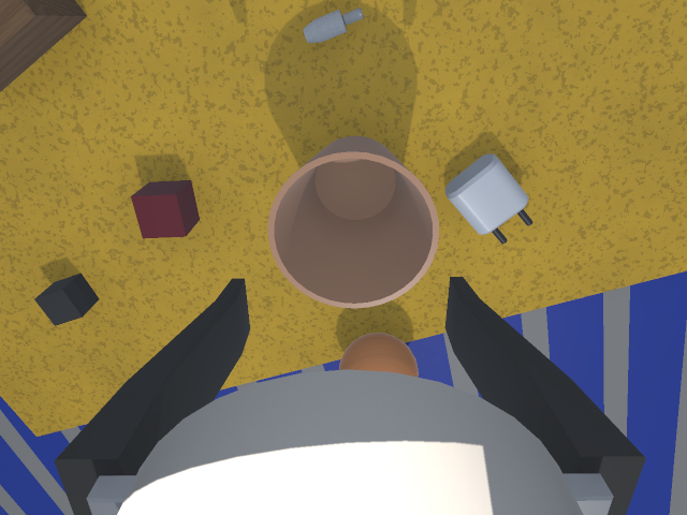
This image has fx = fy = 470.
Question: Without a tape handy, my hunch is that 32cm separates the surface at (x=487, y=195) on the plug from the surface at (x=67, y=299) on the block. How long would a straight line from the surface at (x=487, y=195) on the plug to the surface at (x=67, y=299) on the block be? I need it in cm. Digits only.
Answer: 28.7

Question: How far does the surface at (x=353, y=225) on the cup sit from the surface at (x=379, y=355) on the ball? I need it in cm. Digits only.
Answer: 8.8

